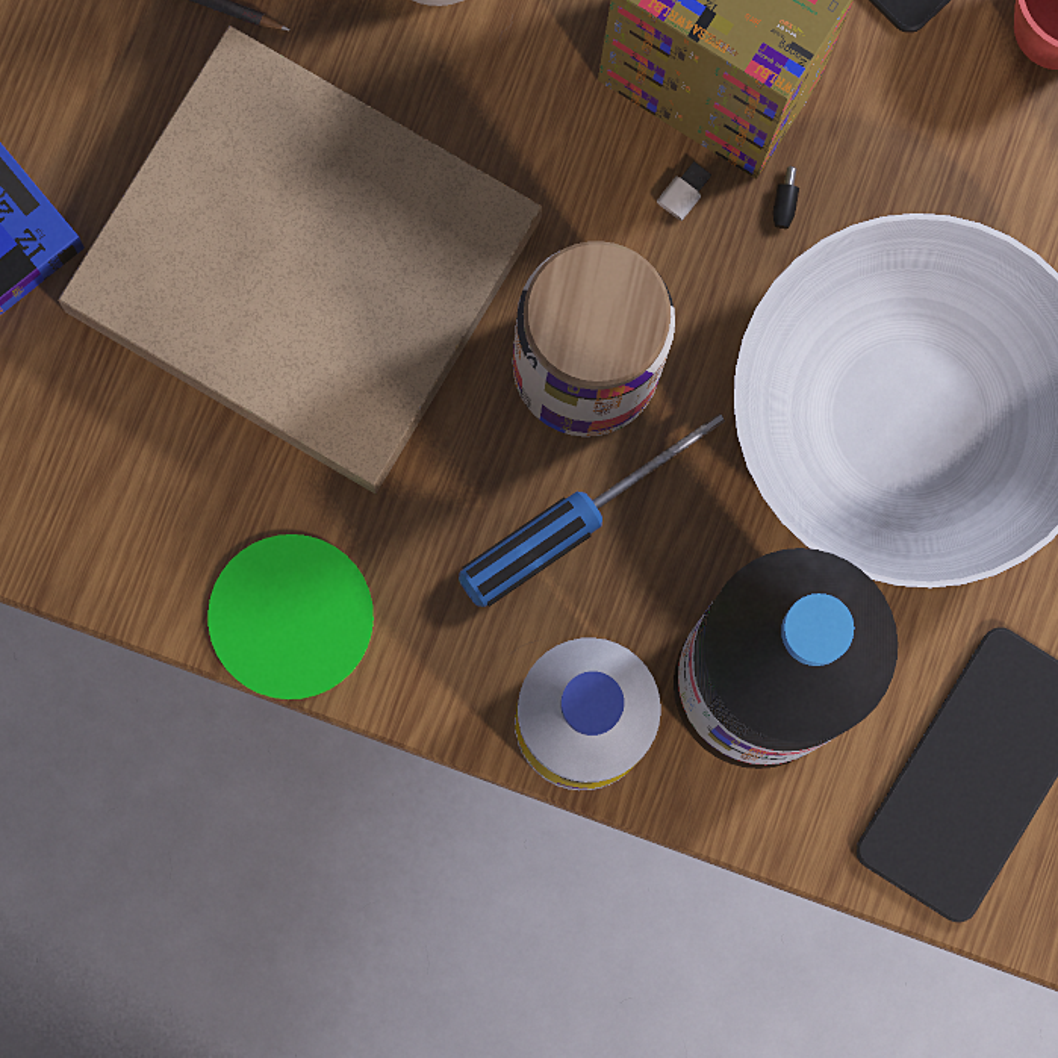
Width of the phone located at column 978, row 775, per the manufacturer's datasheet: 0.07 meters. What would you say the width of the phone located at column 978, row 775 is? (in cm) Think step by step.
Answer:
Actual size ~ 7.0 cm (from the question)
There's nothing to calculate: the width is 7.0 cm.
